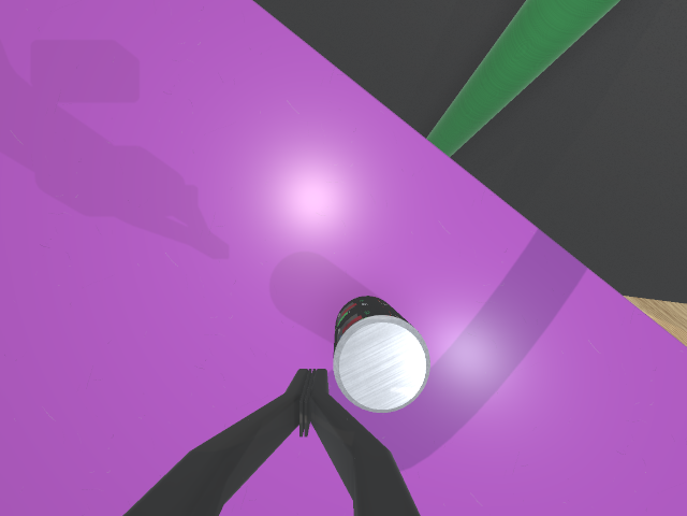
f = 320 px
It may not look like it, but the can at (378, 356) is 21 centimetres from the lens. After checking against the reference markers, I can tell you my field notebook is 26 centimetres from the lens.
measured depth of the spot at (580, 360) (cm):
33
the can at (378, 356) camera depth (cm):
21
